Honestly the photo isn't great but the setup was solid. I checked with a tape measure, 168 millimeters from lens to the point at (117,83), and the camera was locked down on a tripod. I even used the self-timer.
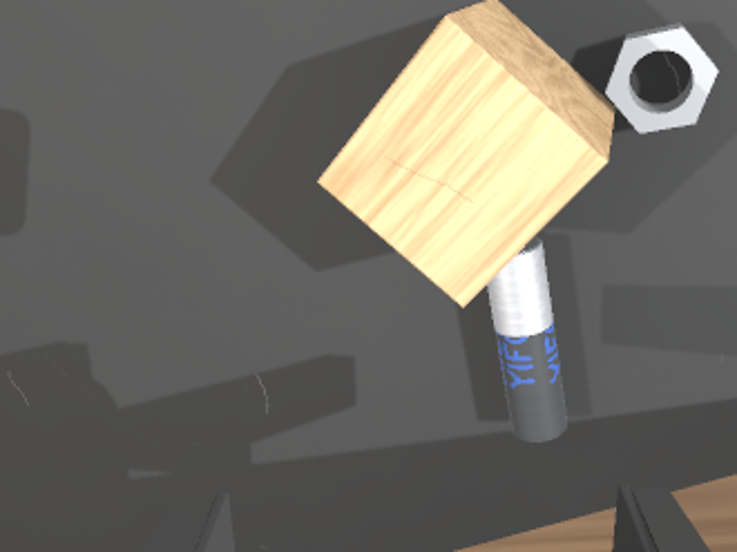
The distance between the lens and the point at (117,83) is 168 millimeters.
